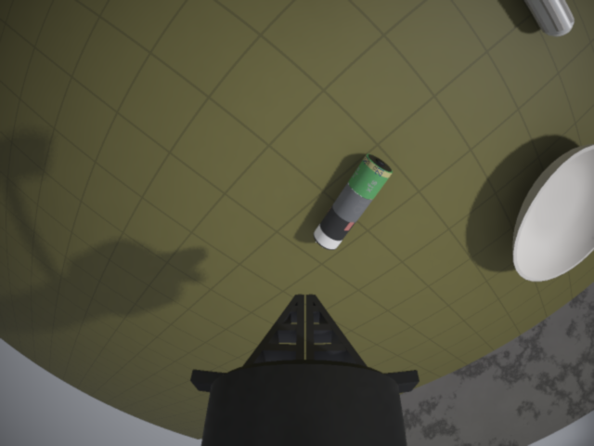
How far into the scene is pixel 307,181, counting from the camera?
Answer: roughly 18.2 cm
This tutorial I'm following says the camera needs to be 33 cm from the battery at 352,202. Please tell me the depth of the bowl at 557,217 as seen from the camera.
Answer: roughly 18.5 cm
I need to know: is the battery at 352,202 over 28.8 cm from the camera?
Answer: no
